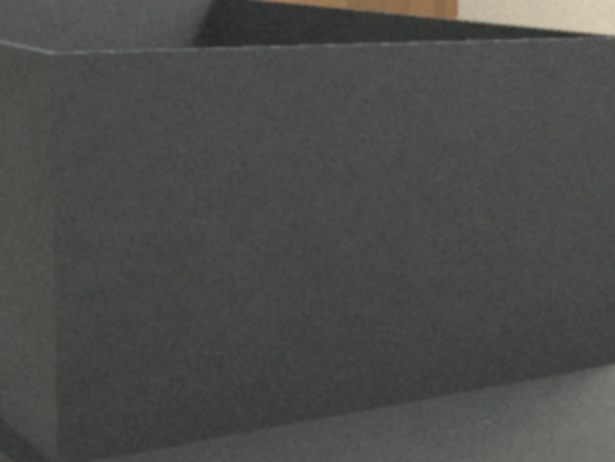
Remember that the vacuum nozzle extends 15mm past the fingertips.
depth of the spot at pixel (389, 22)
The camera is 1156mm from the spot at pixel (389, 22).
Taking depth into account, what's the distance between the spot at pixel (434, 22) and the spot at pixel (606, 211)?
Around 245mm.
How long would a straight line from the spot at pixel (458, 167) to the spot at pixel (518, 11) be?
3734mm
